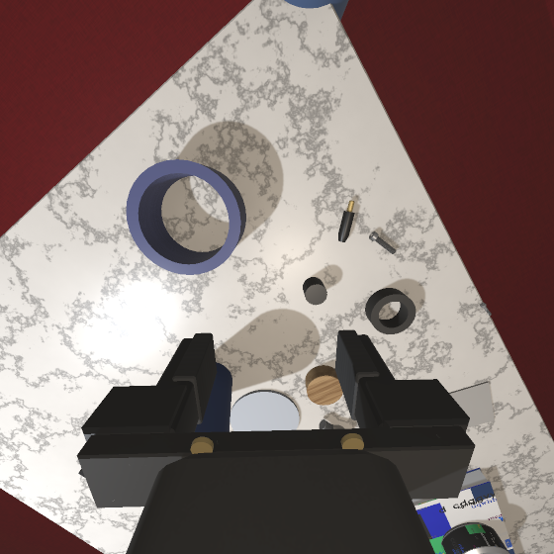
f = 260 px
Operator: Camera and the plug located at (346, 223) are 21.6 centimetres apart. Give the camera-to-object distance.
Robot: 21.6 centimetres.
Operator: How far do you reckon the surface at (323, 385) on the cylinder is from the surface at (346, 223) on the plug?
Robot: 15.8 centimetres.
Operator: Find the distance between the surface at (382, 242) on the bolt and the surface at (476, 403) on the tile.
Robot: 22.1 centimetres.
